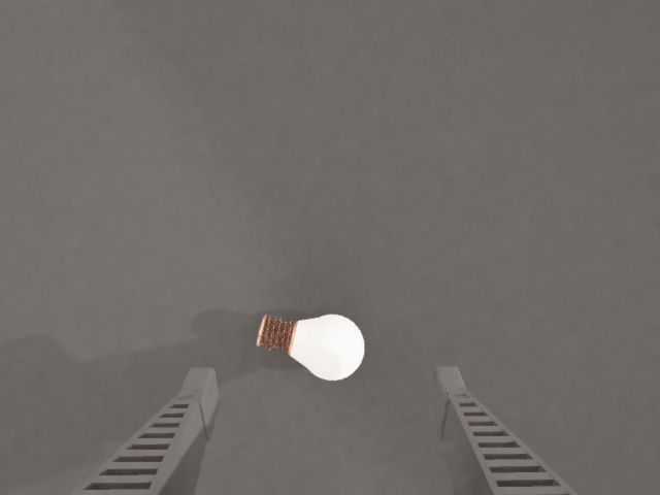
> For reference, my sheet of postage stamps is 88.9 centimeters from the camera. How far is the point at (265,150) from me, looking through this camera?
18.2 centimeters
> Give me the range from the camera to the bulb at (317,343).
15.7 centimeters
